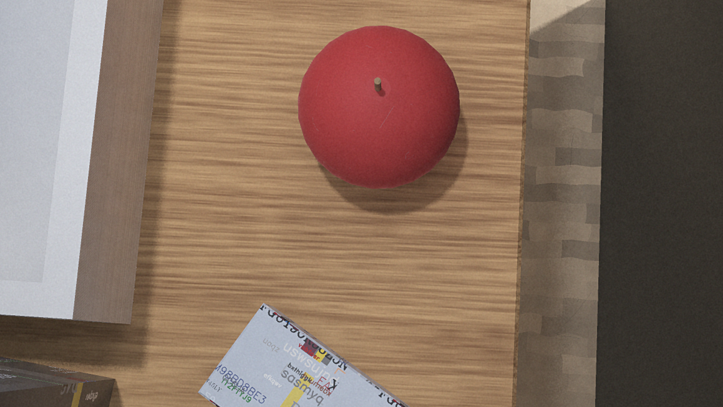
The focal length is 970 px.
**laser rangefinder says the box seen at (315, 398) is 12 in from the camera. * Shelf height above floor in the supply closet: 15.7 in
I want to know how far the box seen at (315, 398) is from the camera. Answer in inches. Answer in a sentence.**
It's 12 in.

